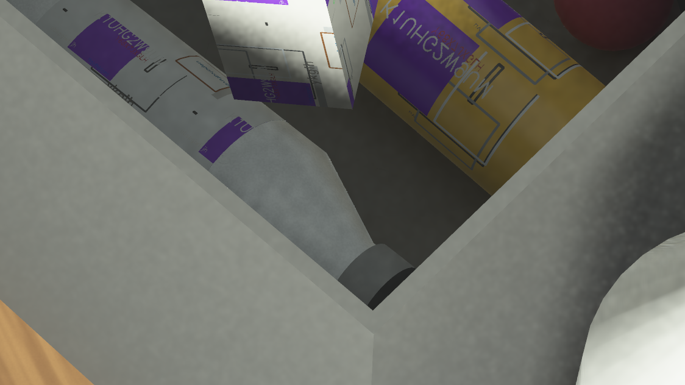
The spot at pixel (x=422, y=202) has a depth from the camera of 81 centimeters.
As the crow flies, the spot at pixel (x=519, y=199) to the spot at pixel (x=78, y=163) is 13 centimeters.
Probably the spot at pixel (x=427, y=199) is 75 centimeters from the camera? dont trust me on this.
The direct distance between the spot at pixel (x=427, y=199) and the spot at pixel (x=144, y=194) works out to 22 centimeters.
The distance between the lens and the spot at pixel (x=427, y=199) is 81 centimeters.
